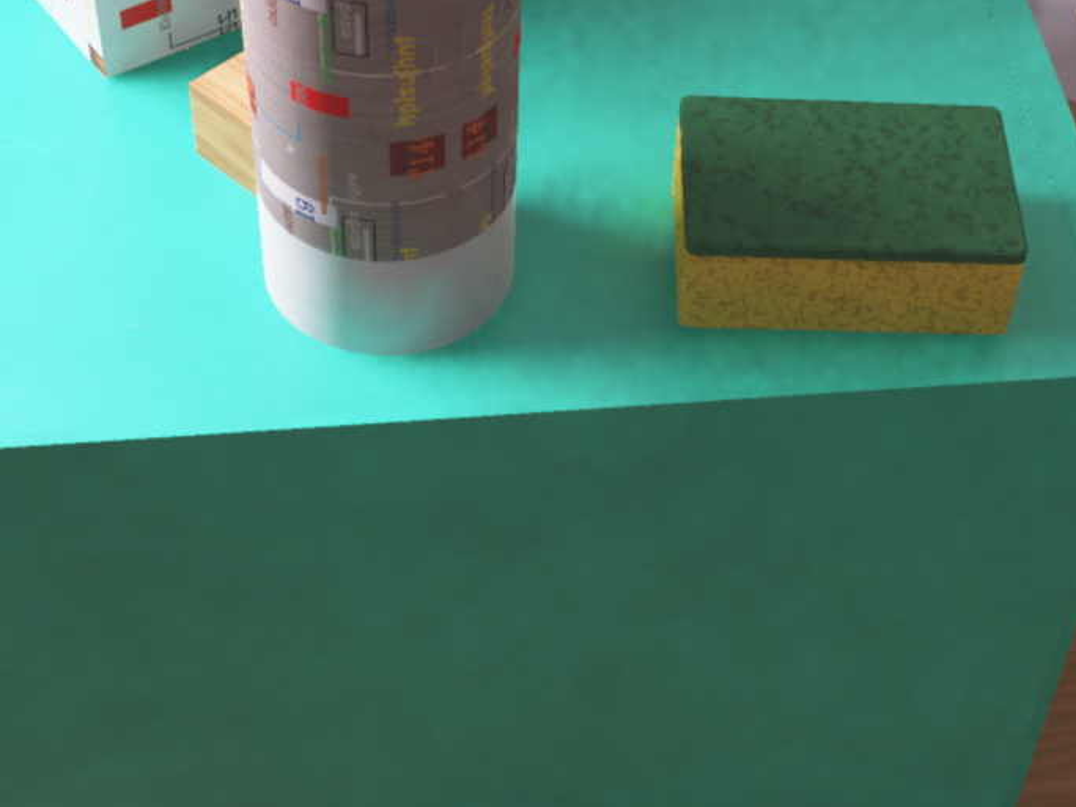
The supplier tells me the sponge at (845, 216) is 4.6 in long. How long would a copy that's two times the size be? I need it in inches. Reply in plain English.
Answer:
That would be 9.2 in.
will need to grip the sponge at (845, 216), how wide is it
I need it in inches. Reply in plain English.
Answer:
For the sponge at (845, 216), the width is 3.2 in.
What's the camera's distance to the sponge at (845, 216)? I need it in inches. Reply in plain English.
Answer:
The camera depth at the sponge at (845, 216) is 28.8 in.
